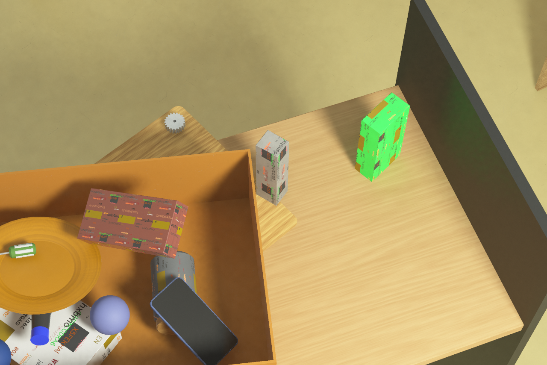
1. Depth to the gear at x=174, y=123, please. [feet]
6.8 feet or so.
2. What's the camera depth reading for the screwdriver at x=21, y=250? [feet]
Roughly 5.9 feet from the viewpoint.
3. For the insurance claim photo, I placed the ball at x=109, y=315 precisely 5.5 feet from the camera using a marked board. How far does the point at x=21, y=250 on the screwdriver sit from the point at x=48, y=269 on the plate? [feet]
I get 0.2 feet.
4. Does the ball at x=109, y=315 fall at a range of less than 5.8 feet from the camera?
yes
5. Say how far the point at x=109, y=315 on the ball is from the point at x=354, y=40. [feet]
I get 5.1 feet.
